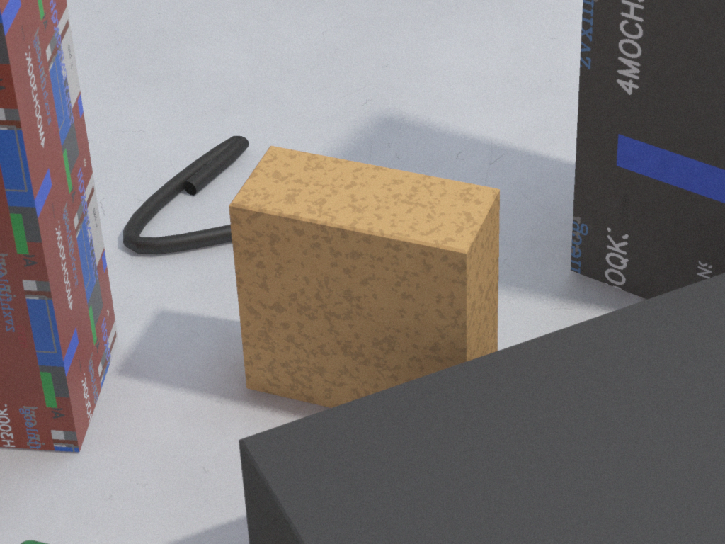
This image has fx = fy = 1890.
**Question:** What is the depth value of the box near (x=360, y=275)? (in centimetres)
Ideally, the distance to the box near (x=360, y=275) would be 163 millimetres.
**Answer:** around 60.2 centimeters

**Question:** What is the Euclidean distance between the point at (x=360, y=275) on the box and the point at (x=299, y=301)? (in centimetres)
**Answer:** around 2.7 centimeters

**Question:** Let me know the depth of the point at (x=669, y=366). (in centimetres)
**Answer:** around 58.5 centimeters

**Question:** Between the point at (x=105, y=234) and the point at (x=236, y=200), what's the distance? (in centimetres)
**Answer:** around 13.4 centimeters

